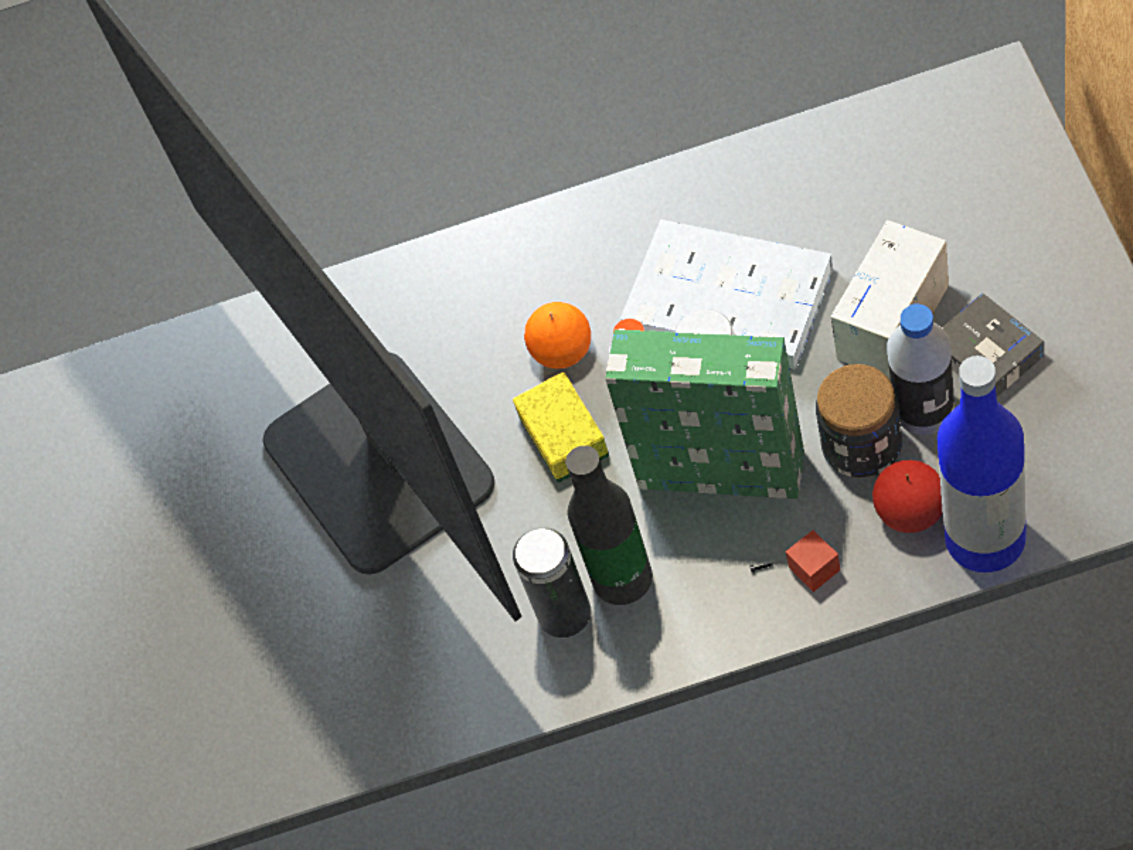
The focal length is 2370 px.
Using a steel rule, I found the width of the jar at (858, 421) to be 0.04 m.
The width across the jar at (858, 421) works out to 0.04 m.
